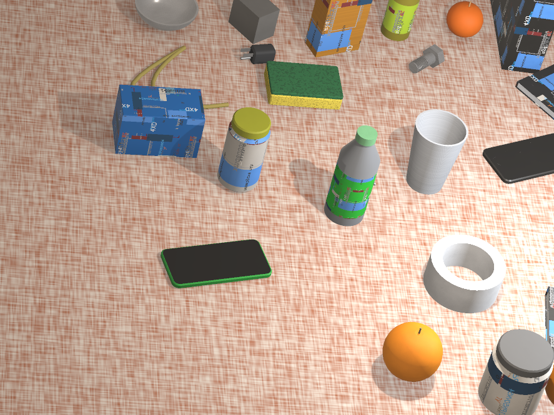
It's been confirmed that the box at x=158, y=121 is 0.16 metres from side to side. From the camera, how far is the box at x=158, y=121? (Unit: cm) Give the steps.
Actual size = 16.0 cm (your figure)
Edge pixels: (112, 118), (203, 124)
Size in pixels = √((203 − 112)² + (124 − 118)²) = 91 px
Focal length ≈ 2220 px
Depth = focal length × actual size / size in pixels = 2220 × 16.0 / 91 = 390.3 cm
